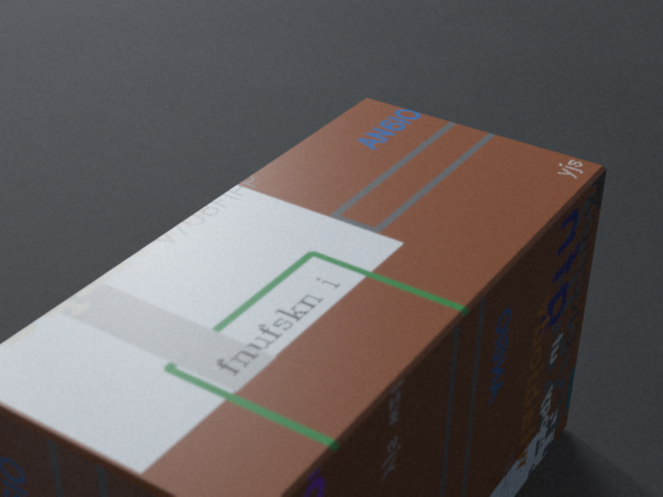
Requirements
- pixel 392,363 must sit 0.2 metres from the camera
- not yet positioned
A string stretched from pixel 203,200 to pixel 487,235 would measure 0.17 metres.
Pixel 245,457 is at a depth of 0.17 metres.
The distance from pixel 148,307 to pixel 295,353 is 0.03 metres.
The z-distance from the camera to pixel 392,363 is 0.19 metres.
